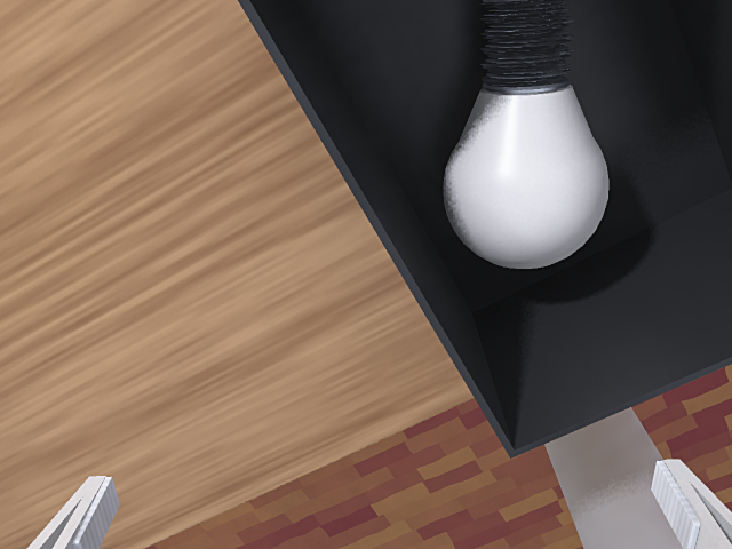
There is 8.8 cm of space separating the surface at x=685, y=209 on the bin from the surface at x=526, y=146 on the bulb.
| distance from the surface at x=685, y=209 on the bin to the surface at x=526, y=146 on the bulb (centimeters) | 8.8 |
